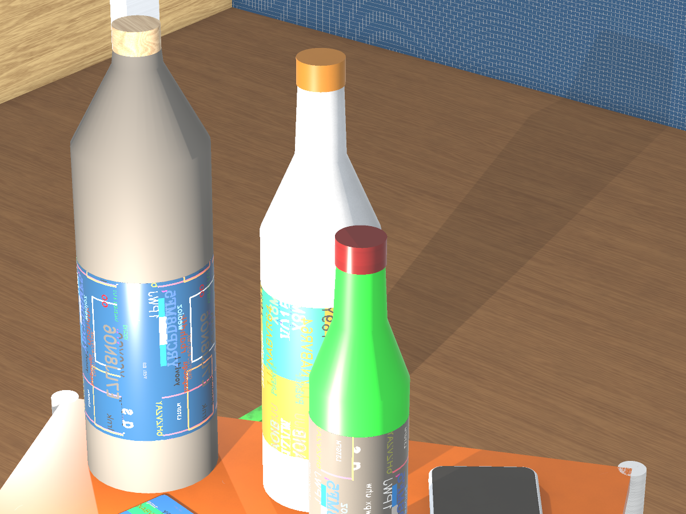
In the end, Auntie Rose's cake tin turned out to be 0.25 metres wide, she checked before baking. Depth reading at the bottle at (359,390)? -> It's roughly 1.23 metres from the lens.
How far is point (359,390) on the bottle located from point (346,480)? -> roughly 0.06 metres
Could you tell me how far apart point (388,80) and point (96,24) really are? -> The distance is about 0.75 metres.
